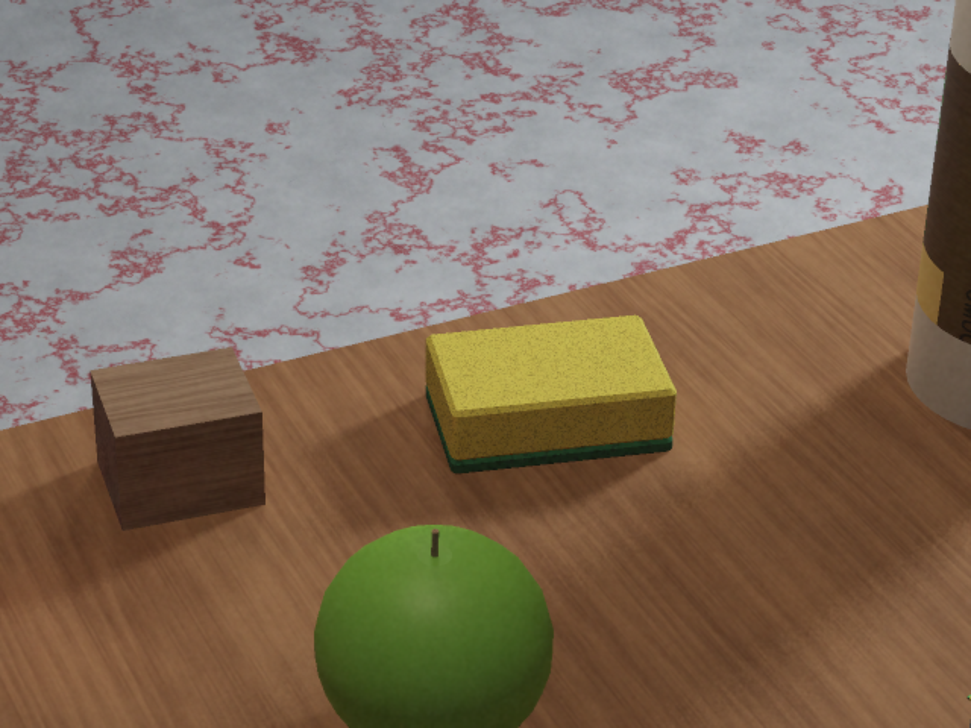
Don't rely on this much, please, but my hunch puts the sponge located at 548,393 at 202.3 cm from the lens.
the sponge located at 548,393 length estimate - 10 cm.
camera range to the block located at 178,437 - 96.5 cm.
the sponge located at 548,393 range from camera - 101 cm.
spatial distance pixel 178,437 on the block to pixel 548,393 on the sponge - 15 cm.
